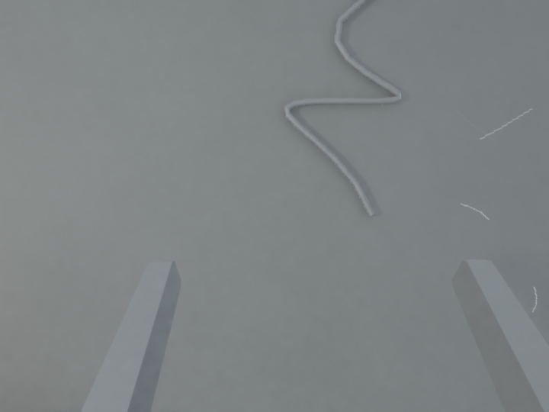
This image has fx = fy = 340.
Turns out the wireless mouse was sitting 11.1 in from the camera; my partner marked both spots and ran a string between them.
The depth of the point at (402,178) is 7.8 in.
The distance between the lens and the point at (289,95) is 7.6 in.
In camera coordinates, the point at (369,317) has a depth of 7.5 in.
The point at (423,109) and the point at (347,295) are 4.6 in apart.
